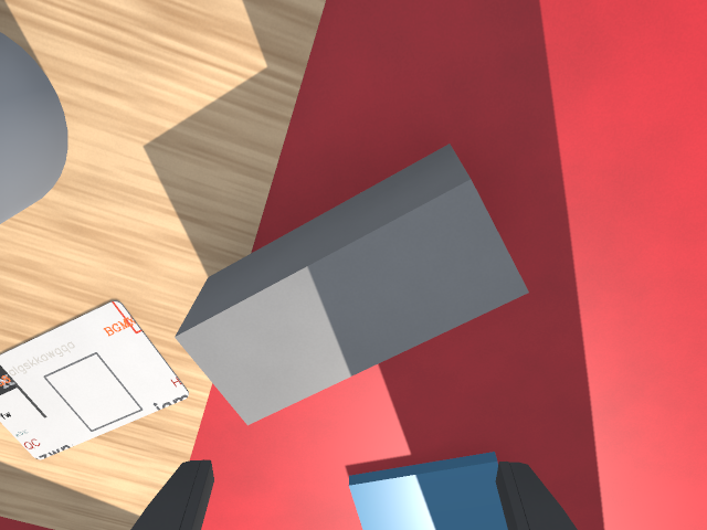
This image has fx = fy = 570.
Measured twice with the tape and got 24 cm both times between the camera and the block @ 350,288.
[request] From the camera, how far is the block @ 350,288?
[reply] The answer is 24 cm.
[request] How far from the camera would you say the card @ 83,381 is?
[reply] That's 33.4 cm.
